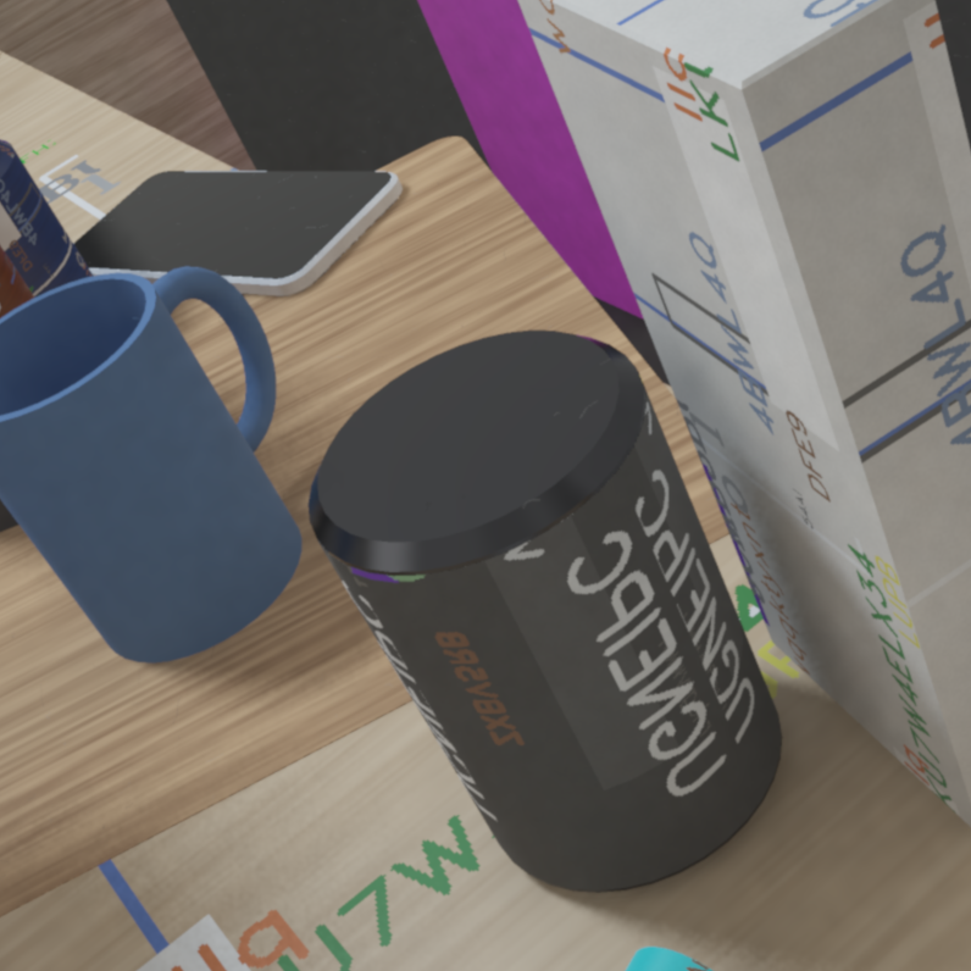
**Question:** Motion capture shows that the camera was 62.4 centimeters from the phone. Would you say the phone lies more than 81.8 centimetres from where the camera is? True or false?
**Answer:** false

